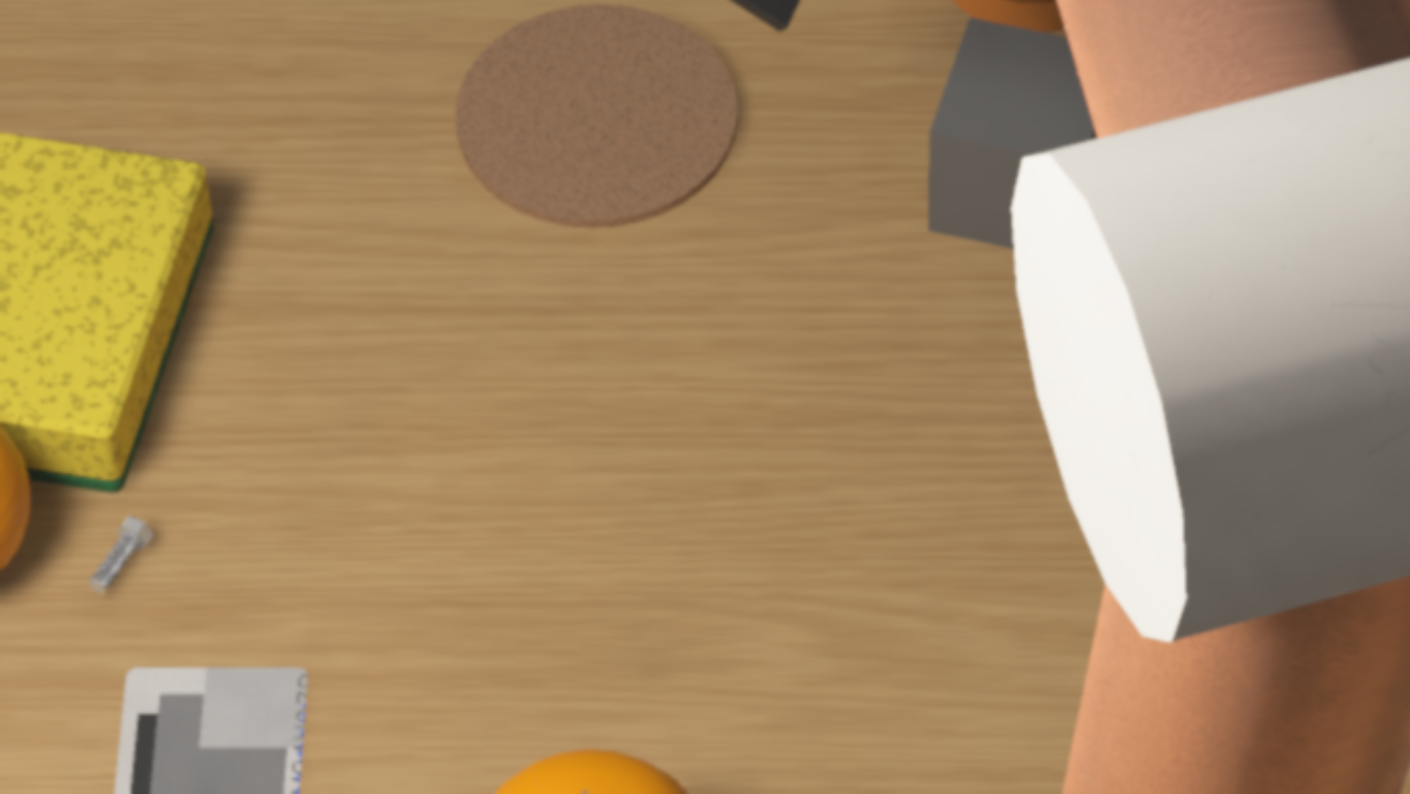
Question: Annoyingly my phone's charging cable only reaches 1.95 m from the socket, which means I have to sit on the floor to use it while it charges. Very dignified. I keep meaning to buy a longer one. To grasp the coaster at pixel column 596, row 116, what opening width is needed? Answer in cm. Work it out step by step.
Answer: Distance: about 175.3 cm
Edges: (457, 115), (737, 115)
Size in the image = 737 - 457 = 280 px
Focal length: about 5450 px
True size = distance * size in the image / focal length = 175.3 * 280 / 5450 = 9.0 cm
